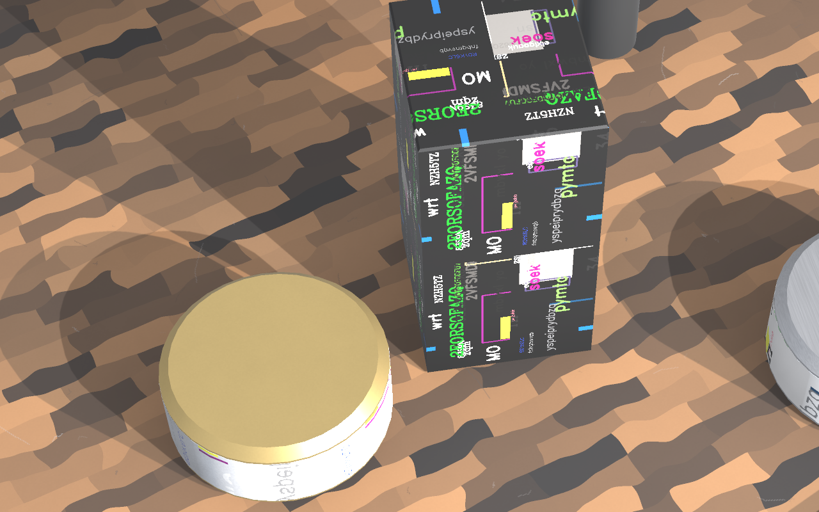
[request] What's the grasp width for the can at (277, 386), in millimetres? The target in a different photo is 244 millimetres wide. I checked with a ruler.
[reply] 83 millimetres.
